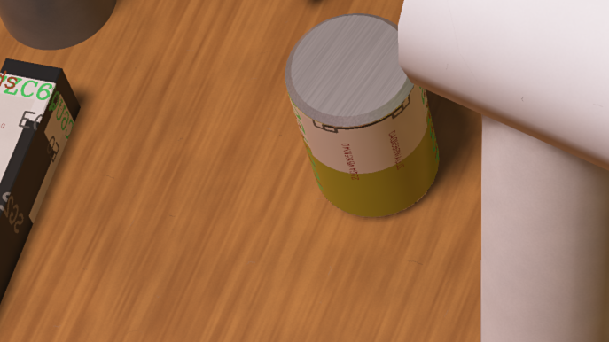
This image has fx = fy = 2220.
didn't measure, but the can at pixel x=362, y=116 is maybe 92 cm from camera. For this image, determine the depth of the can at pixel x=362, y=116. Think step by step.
True size ≈ 7.2 cm
Endpoints: (301, 135), (425, 95)
Size in pixels = √((425 - 301)² + (135 - 95)²) = 130 px
Depth = focal length · true size / size in pixels = 2220 · 7.2 / 130 = 123.0 cm
